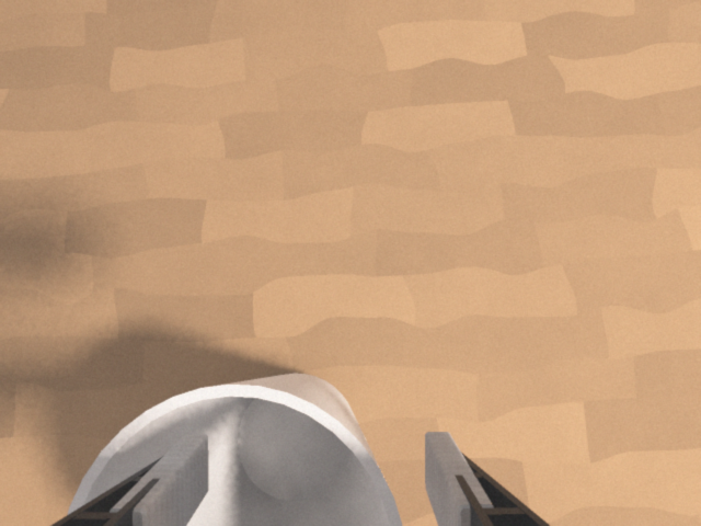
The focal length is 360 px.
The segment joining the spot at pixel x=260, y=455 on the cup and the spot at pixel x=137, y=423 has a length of 3.8 inches.
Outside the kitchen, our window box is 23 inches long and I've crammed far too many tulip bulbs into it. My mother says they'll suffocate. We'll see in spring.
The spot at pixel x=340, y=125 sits 7.9 inches from the camera.
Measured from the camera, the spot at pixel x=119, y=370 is 7.4 inches away.
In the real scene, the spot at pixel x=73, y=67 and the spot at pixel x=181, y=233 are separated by 4.7 inches, point to point.
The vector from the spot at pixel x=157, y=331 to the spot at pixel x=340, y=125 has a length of 5.8 inches.
